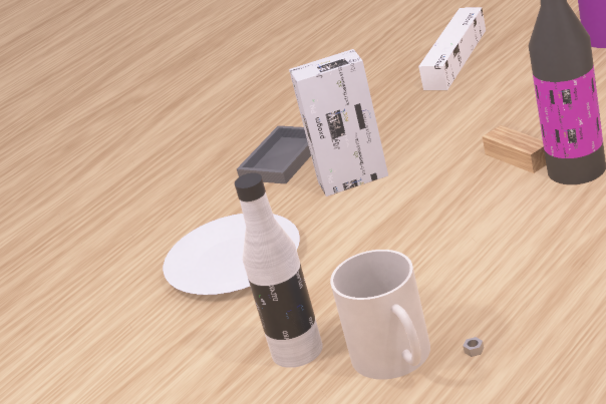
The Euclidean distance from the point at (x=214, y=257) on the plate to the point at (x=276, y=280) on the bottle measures 0.3 metres.
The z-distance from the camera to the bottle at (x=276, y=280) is 1.4 metres.
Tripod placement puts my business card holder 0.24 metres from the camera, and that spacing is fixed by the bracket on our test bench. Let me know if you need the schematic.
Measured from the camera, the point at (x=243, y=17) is 2.3 metres away.
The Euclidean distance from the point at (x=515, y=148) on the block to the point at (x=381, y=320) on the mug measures 0.4 metres.
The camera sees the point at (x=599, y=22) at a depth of 1.9 metres.
